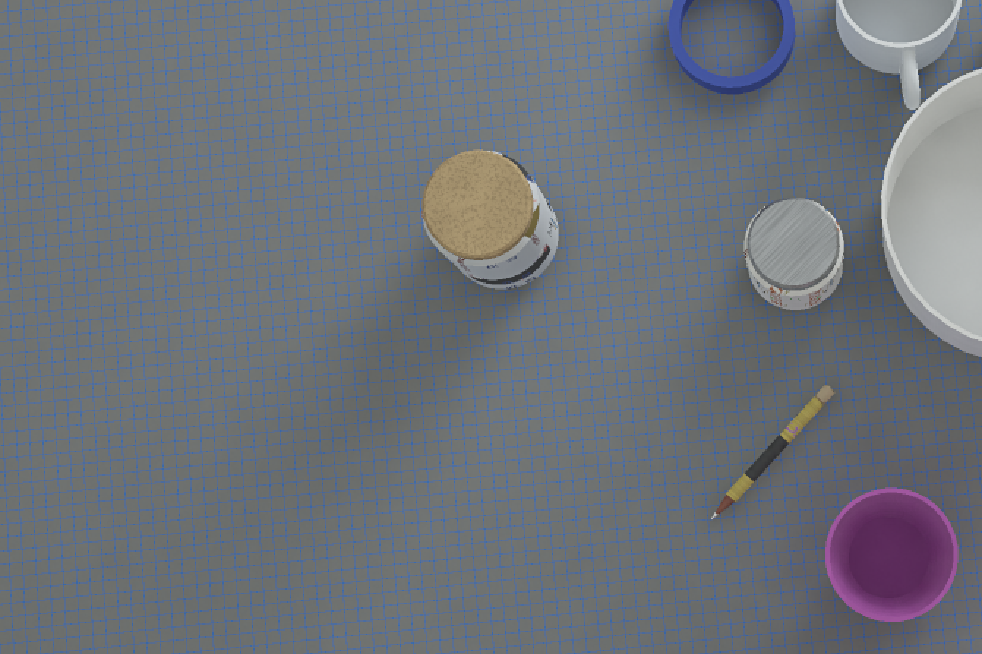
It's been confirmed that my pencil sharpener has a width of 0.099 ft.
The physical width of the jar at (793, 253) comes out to 0.2 ft.
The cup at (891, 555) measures 0.3 ft across.
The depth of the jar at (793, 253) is 5.7 ft.
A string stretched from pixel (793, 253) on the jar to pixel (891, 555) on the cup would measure 0.8 ft.
